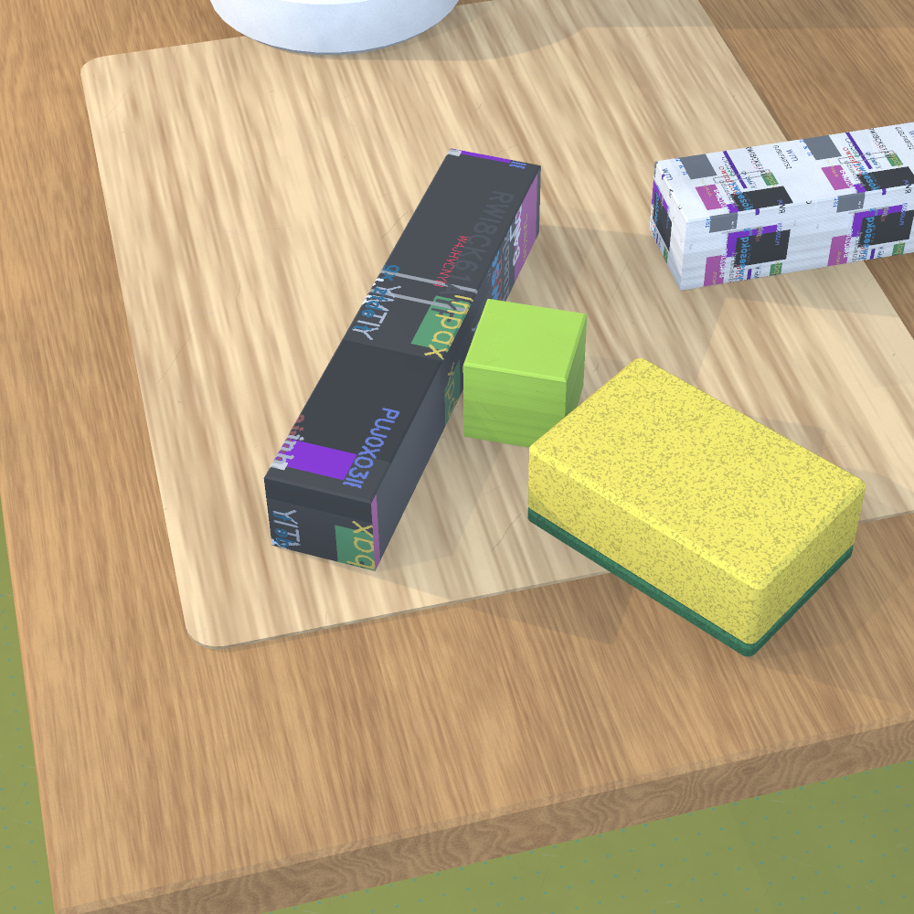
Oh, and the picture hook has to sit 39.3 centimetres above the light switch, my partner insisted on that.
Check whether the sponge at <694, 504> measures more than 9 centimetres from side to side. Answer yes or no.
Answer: no
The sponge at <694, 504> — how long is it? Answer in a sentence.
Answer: The span of the sponge at <694, 504> along its longest direction is 11.1 centimetres.
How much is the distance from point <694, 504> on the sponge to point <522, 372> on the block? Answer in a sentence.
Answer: Measured point to point, point <694, 504> on the sponge and point <522, 372> on the block are 8.9 centimetres apart.
